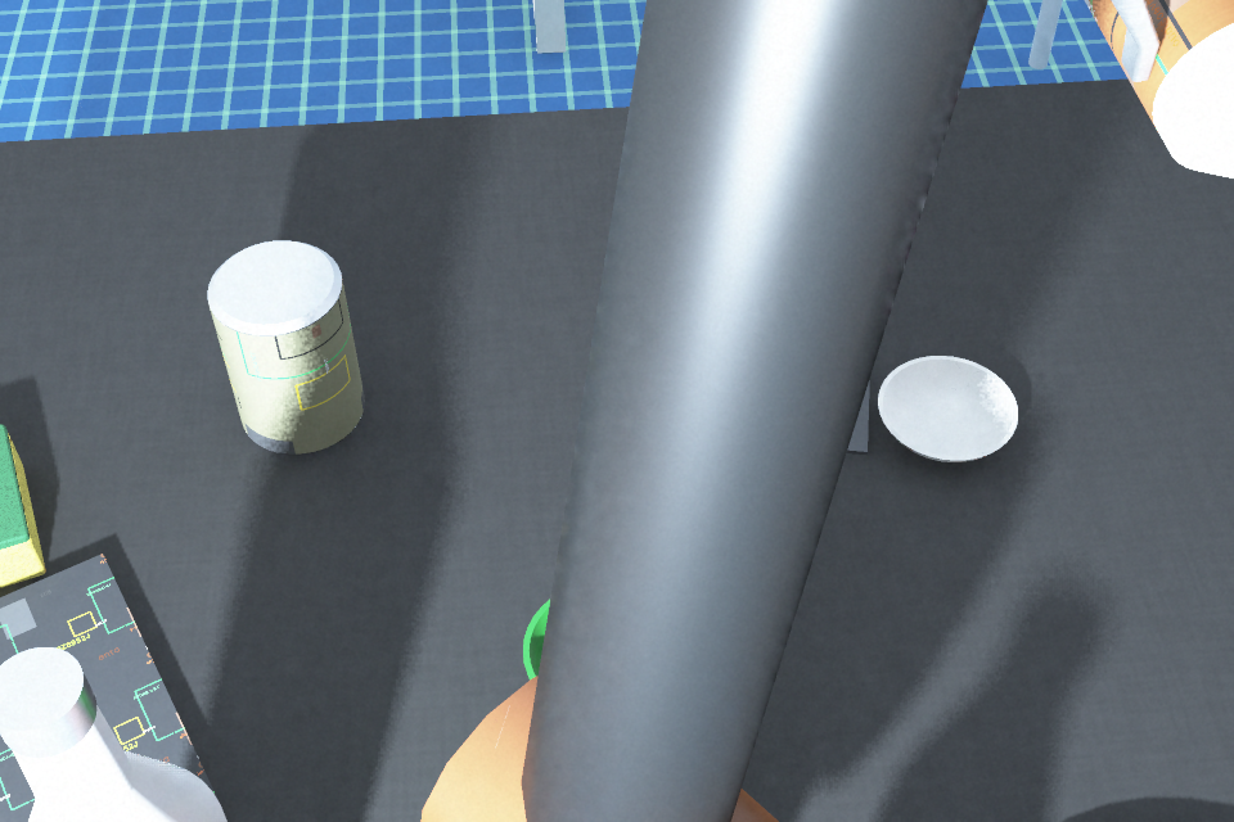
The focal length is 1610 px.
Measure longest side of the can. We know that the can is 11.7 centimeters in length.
Based on your figure, 11.7 centimeters.
